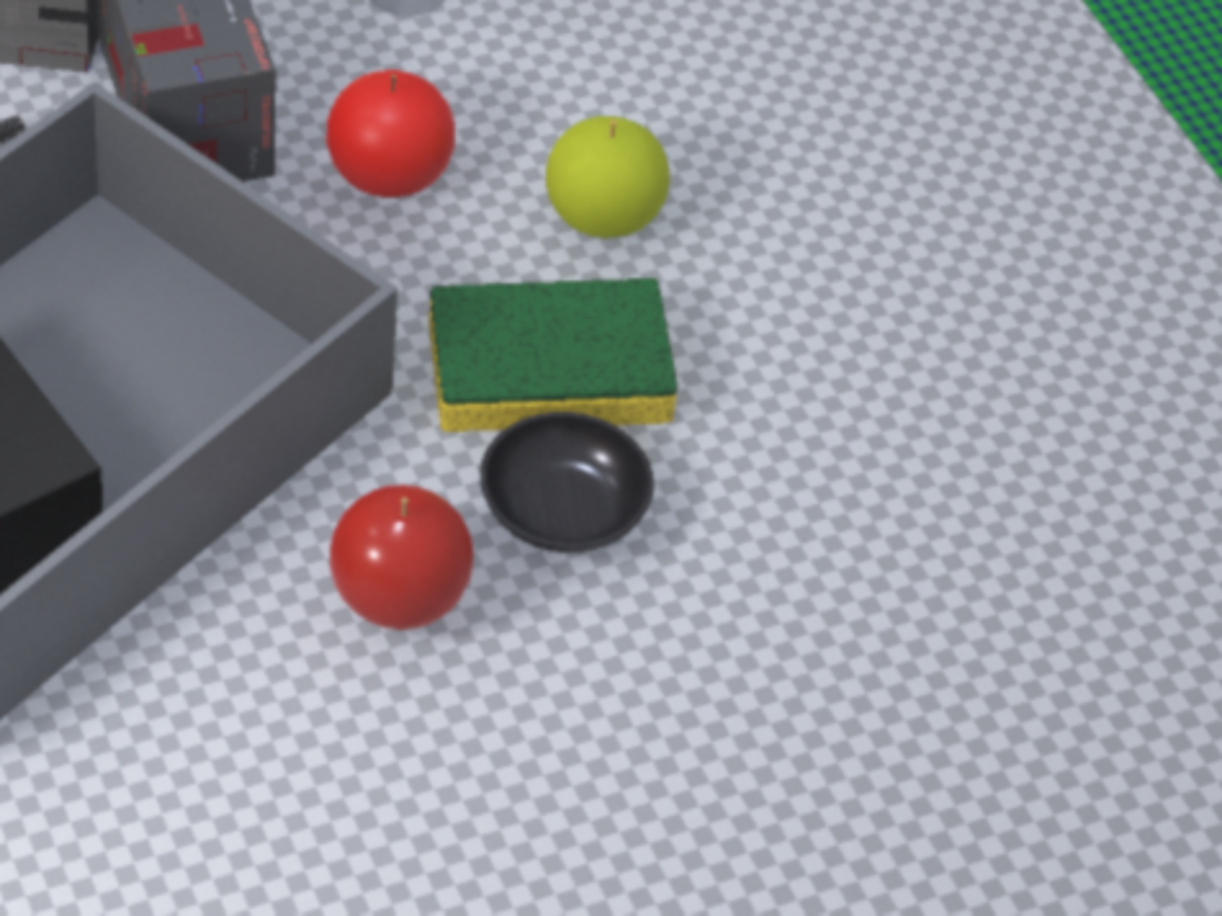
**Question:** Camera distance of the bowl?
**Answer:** 1.64 meters

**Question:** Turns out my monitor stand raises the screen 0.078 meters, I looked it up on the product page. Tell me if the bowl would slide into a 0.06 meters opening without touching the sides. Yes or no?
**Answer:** no

